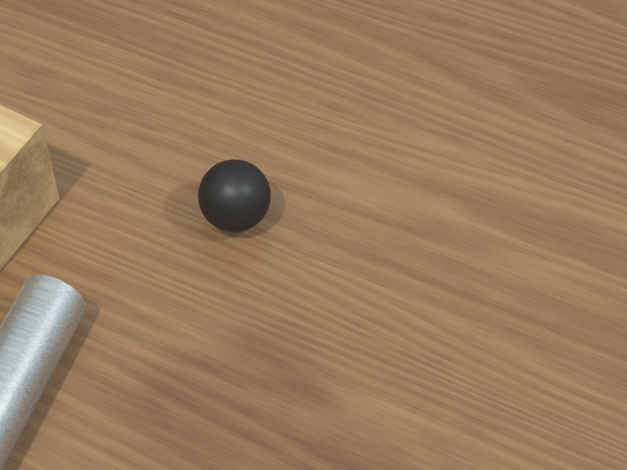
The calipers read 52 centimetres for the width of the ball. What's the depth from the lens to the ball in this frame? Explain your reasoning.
52 centimetres can't be right, so I'll go by the picture.
Real span ≈ 3.0 cm
Edge pixels: (198, 195), (270, 195)
Span in the image = 270 − 198 = 72 px
Focal length ≈ 1260 px
Distance = focal length × real span ÷ span in the image = 1260 × 3.0 ÷ 72 = 52.5 cm
